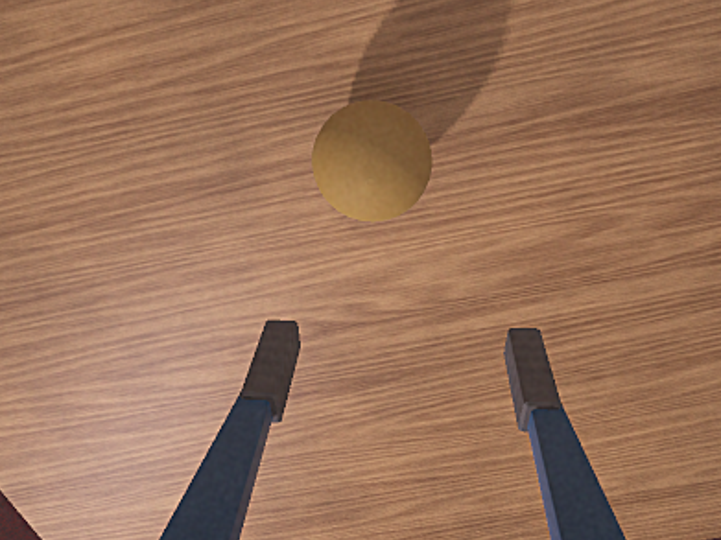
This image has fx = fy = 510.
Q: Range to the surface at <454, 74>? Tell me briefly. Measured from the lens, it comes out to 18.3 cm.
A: Depth: 18.3 cm.
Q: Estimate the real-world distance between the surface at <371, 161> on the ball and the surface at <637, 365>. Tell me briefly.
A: 18 cm
